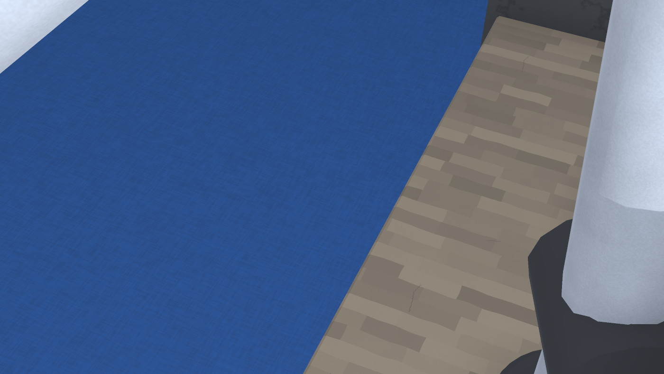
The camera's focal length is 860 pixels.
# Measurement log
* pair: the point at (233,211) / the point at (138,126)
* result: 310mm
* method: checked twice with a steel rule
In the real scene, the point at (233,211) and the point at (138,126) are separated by 310mm, point to point.
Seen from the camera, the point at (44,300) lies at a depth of 1418mm.
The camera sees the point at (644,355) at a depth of 283mm.
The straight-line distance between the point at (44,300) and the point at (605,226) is 1294mm.
